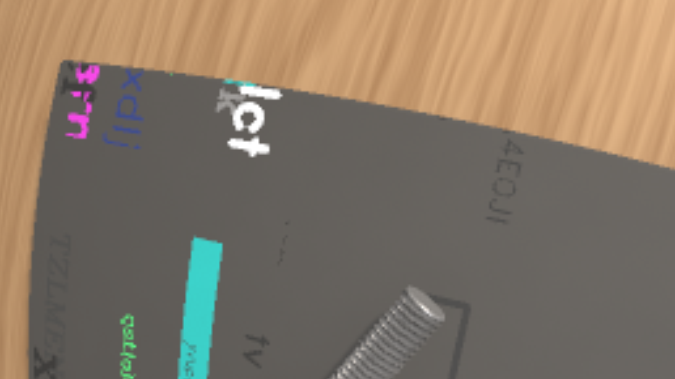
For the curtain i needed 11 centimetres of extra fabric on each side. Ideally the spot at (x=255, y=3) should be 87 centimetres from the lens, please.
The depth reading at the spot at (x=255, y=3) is 17.4 centimetres.
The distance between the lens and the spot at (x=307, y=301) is 15.3 centimetres.
